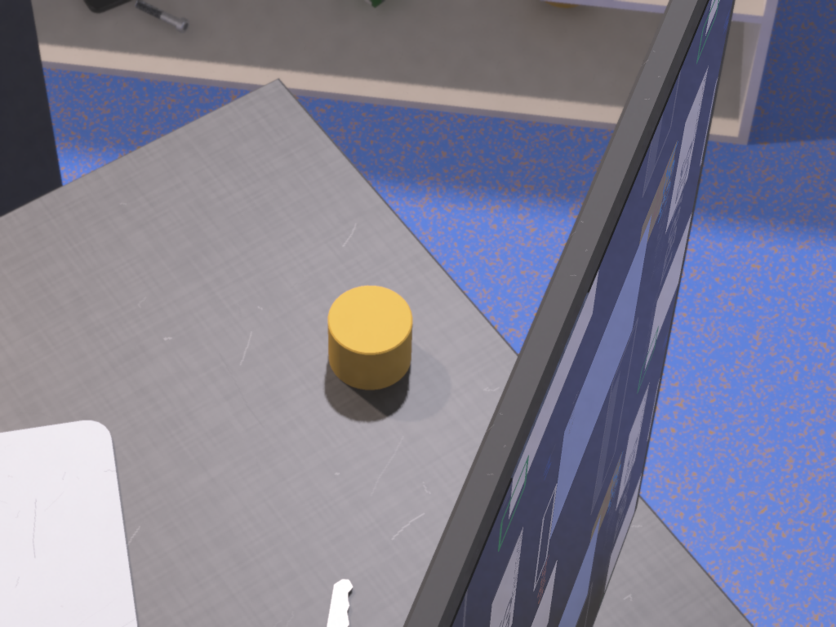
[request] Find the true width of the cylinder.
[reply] Roughly 3.7 centimetres.
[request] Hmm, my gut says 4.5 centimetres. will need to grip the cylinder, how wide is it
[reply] Roughly 3.7 centimetres.
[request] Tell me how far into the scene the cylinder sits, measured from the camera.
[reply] Roughly 102.1 centimetres.
